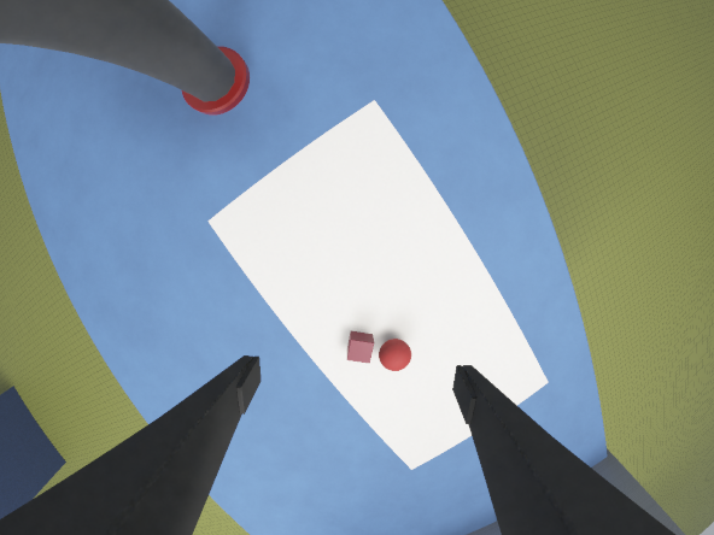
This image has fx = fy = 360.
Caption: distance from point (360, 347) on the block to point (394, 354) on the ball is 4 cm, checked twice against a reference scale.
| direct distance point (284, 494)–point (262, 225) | 41 cm. |
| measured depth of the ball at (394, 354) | 40 cm. |
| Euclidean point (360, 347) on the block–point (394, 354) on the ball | 4 cm. |
